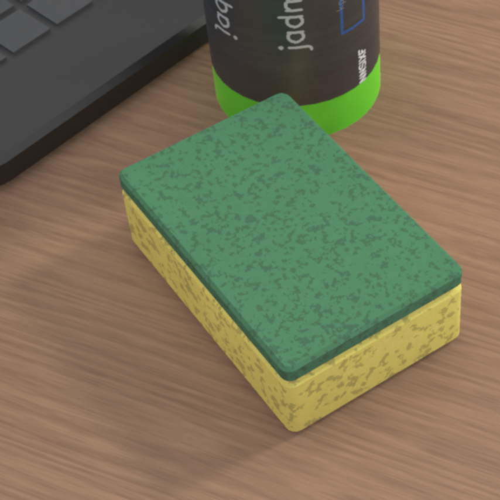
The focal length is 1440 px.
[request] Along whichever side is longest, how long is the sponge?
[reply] ~0.094 meters
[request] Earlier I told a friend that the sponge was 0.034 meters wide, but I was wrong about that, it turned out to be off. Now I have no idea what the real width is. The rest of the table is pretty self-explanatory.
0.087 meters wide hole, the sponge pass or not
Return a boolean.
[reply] True
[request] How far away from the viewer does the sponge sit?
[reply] ~0.394 meters
